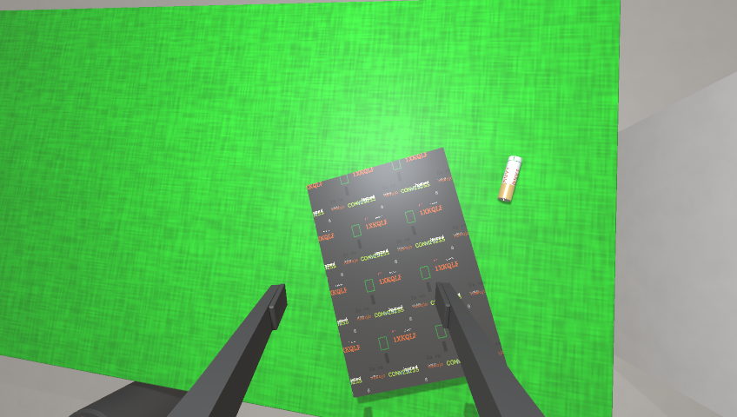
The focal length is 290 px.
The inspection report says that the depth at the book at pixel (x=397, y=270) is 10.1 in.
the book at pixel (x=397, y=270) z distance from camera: 10.1 in.
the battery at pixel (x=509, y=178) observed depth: 10.4 in.
